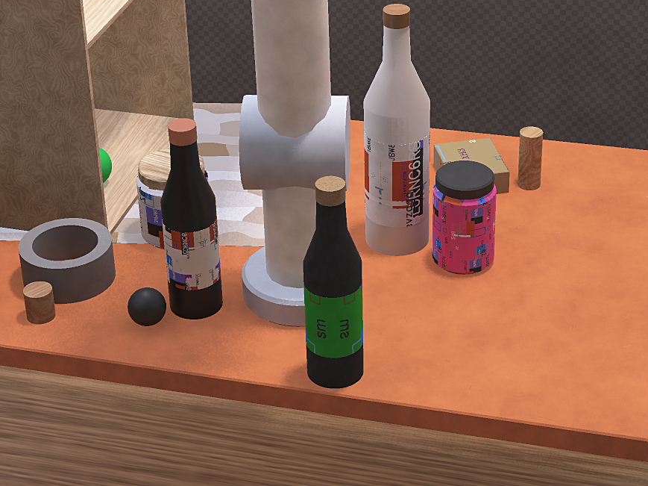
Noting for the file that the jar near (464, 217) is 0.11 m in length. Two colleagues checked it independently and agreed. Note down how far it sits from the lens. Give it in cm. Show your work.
Real span ≈ 11.0 cm (given)
Edges: (464, 160), (464, 274)
Span in pixels = 274 - 160 = 114 px
Focal length ≈ 1560 px
Depth = focal length · real span / span in pixels = 1560 · 11.0 / 114 = 150.5 cm
